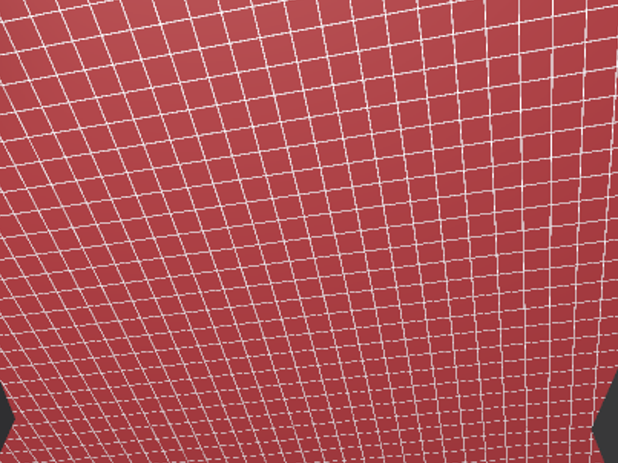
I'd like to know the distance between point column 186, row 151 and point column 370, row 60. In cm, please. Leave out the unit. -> 8.6
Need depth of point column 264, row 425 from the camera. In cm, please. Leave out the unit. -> 37.8
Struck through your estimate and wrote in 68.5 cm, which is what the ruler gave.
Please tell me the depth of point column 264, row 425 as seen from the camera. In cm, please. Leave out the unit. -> 68.5
